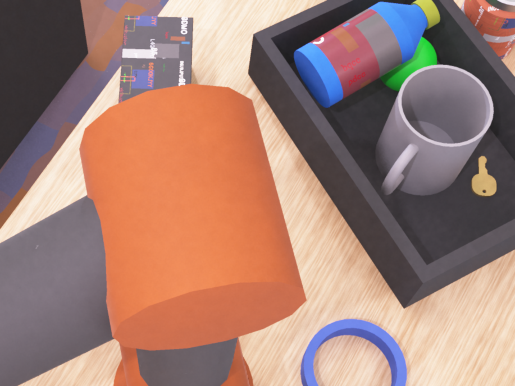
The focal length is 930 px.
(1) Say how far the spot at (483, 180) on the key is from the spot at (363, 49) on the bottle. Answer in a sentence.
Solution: They're about 0.191 metres apart.
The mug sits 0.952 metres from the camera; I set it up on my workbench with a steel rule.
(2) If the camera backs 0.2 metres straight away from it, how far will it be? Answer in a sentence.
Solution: Going by the figure you gave, it's 1.152 metres.
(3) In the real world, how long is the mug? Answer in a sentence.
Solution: It's 0.134 metres long.
